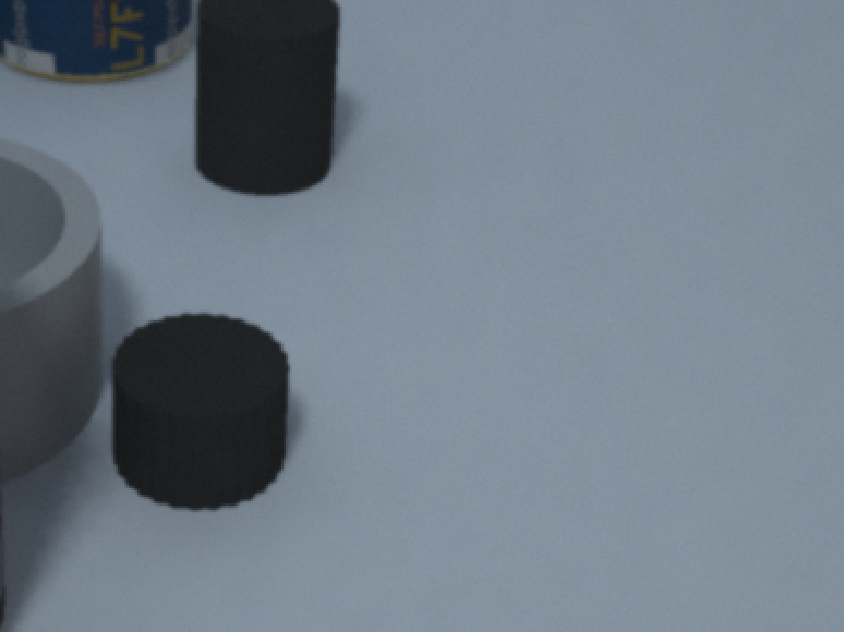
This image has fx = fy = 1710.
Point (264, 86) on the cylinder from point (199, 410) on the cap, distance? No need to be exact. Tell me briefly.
approx 14 cm

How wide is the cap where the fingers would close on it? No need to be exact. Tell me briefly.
It's about 4 cm across.

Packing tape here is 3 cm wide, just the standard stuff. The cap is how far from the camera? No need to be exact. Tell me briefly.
That's 39 cm.

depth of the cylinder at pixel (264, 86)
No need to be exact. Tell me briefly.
Approximately 51 cm.

